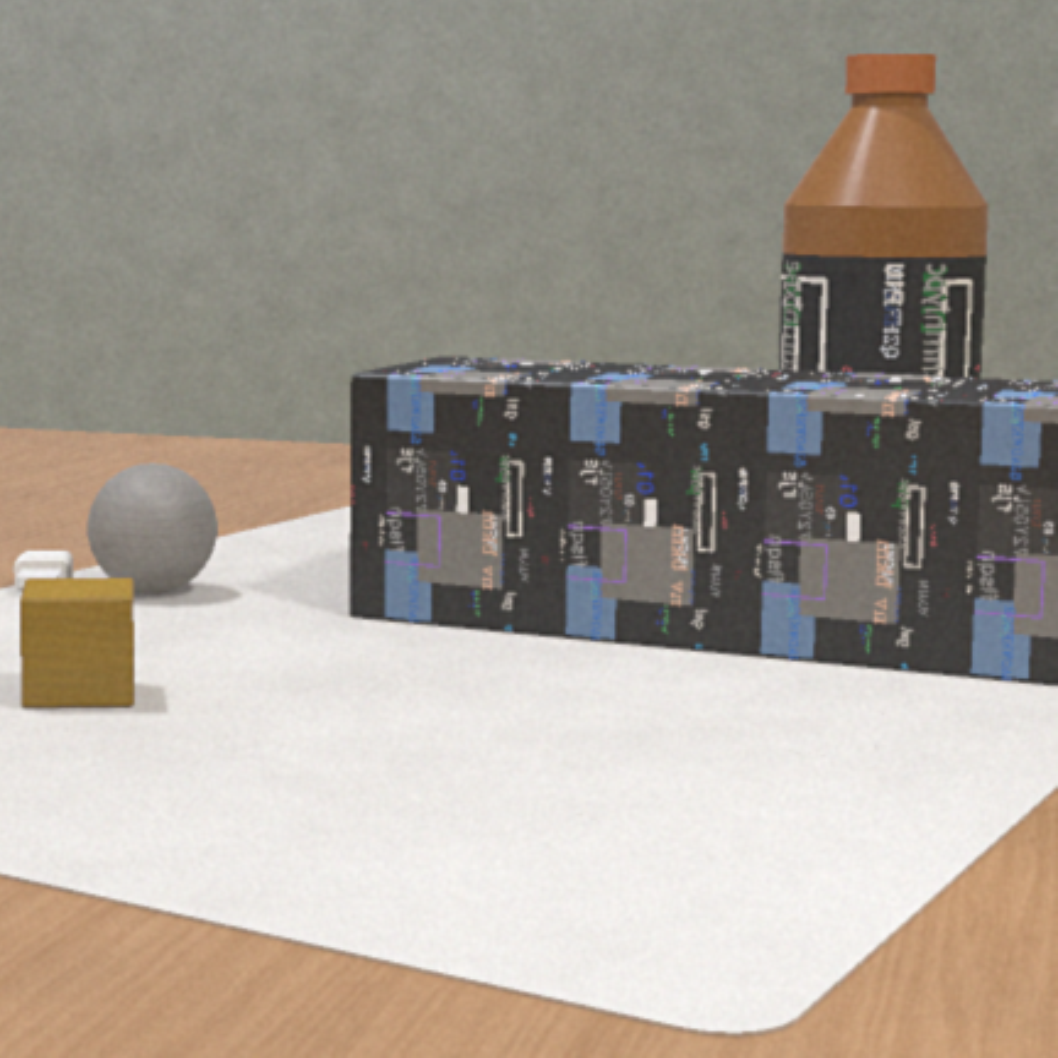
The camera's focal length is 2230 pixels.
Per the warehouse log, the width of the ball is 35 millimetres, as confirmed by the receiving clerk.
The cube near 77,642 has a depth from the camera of 488 millimetres.
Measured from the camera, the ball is 605 millimetres away.
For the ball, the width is 35 millimetres.
